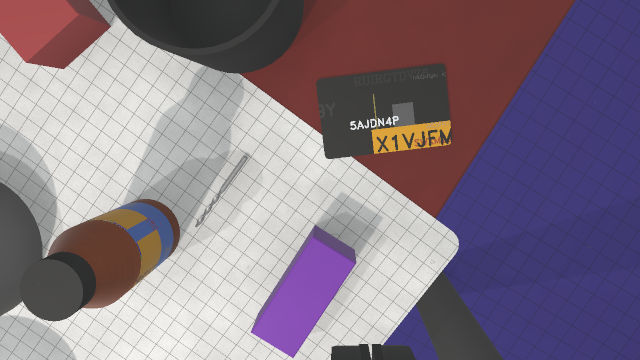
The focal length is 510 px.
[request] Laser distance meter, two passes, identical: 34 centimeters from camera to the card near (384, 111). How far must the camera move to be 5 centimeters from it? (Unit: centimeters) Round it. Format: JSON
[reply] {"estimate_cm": 29}
